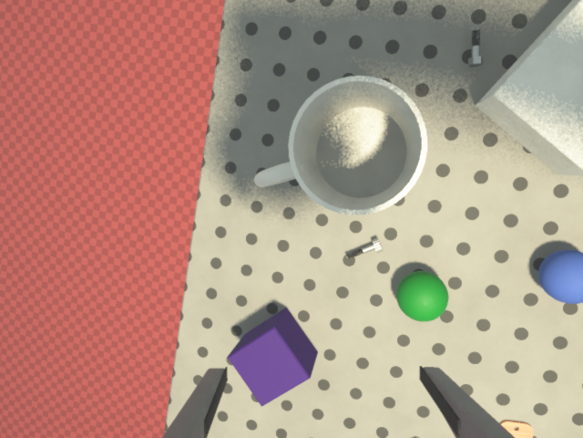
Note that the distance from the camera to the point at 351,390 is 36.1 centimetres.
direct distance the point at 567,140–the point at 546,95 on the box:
3.2 centimetres
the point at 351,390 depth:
36.1 centimetres
